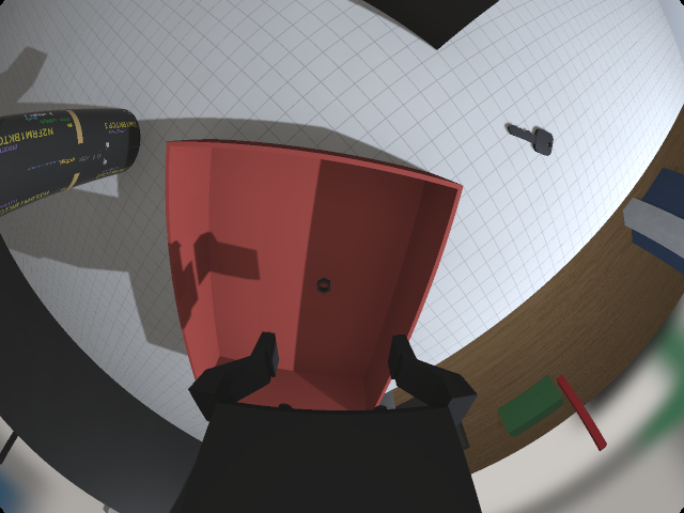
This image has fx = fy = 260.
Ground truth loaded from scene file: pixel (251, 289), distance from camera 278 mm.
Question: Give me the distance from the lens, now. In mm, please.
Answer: 278 mm.

